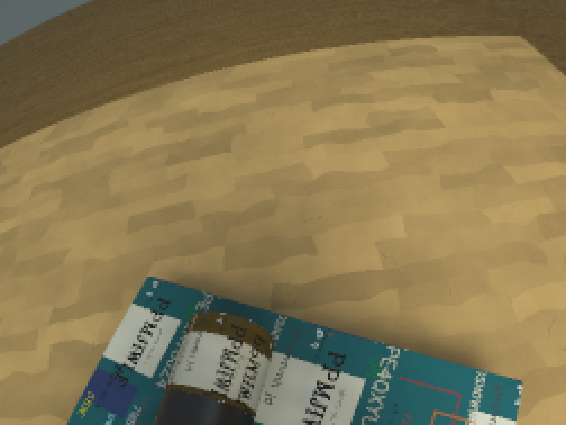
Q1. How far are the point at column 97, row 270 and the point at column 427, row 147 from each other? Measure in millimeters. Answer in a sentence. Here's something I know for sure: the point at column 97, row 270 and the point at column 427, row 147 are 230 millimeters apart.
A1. I get 230 millimeters.

